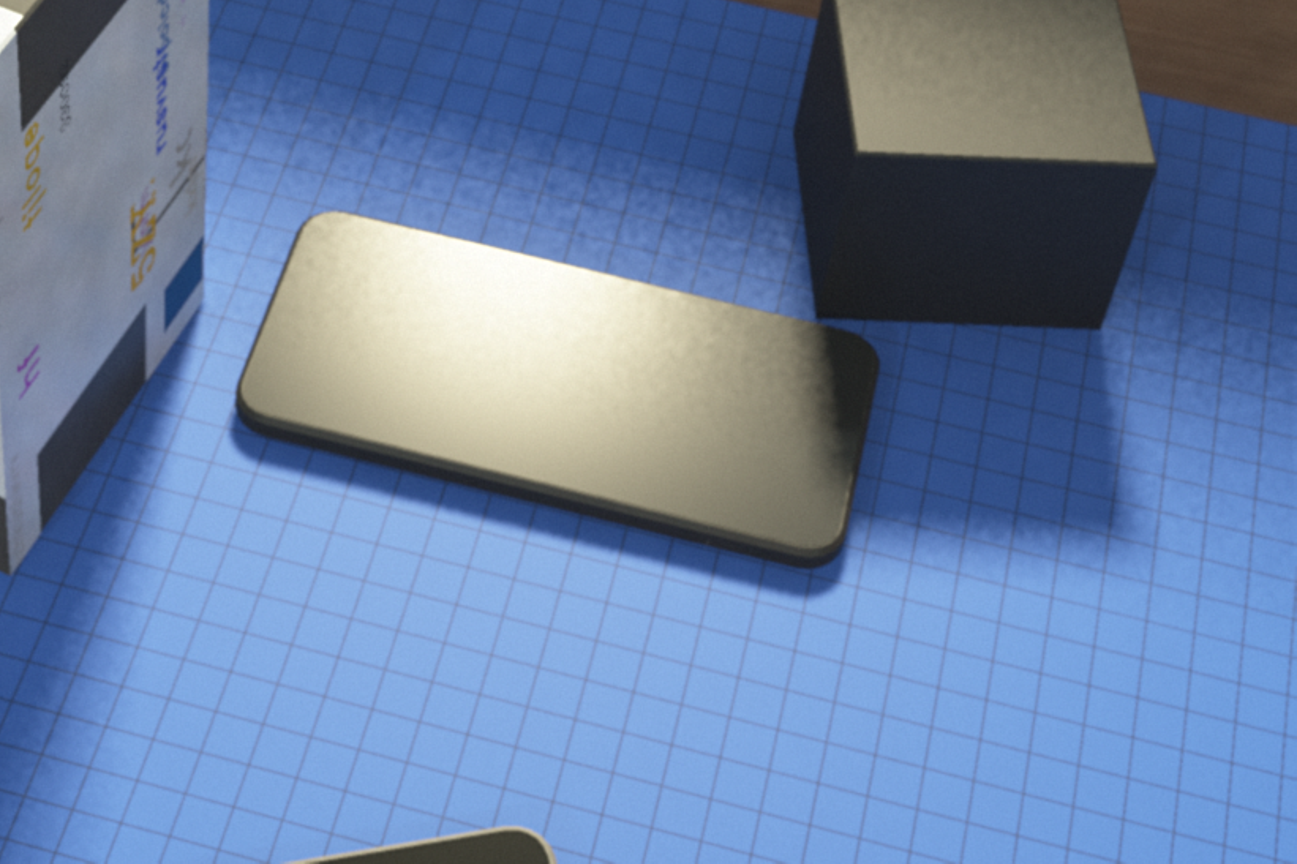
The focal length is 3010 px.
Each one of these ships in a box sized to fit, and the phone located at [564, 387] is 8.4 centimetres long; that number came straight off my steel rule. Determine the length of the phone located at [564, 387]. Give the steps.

Physical size ≈ 8.4 cm (your figure)
Answer: 8.4 cm
